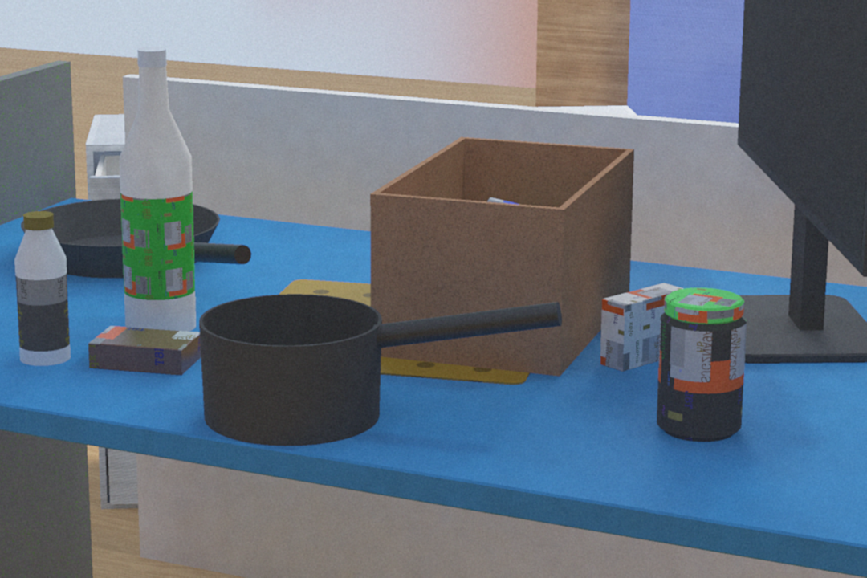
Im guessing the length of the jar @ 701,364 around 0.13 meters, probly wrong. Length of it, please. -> About 0.14 meters
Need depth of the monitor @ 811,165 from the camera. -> About 2.04 meters
